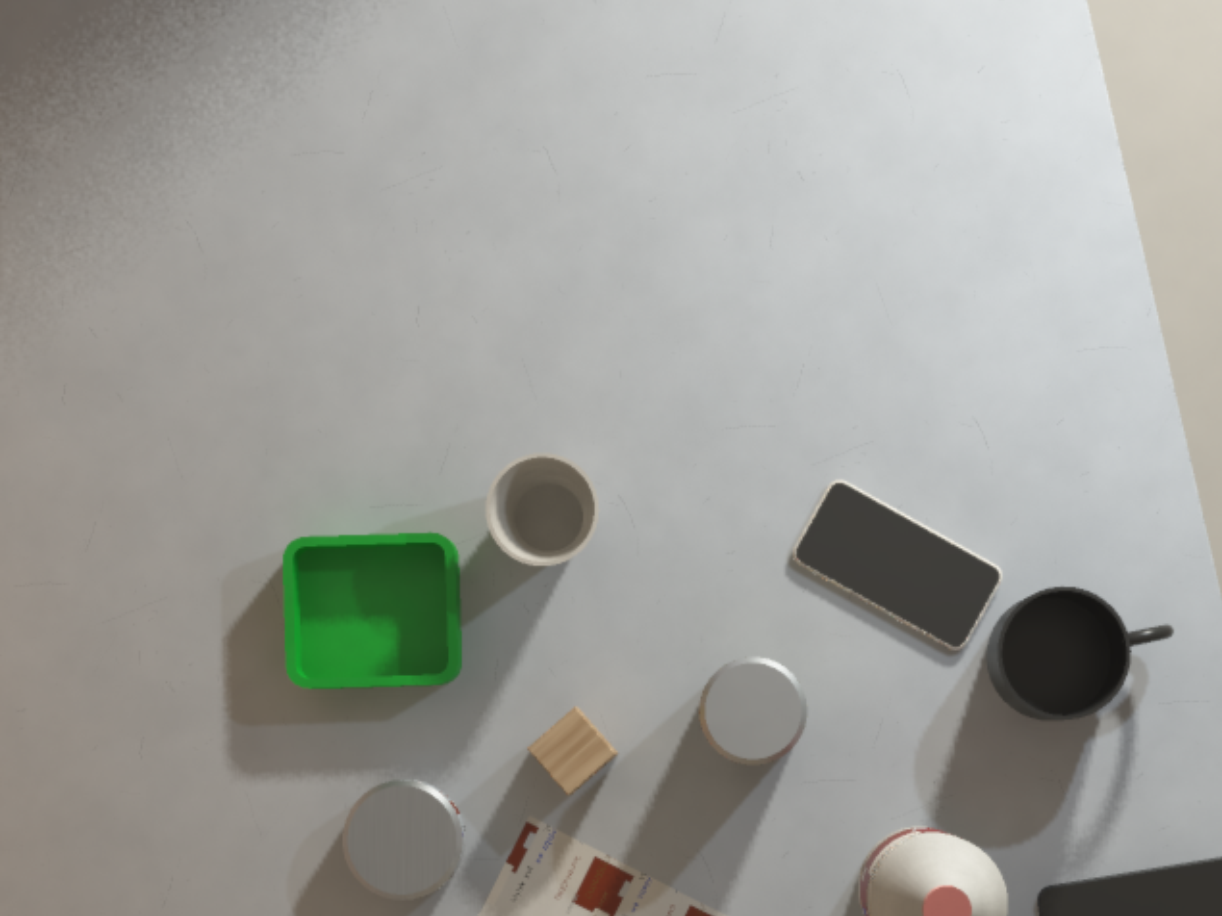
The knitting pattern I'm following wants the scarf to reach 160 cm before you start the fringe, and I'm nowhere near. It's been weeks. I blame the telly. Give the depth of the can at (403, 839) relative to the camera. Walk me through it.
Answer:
True size ~ 8.6 cm
Endpoints: (343, 839), (464, 839)
Size in the image = 464 - 343 = 121 px
Focal length ~ 3200 px
Distance from the camera = focal length * true size / size in the image = 3200 * 8.6 / 121 = 227.4 cm
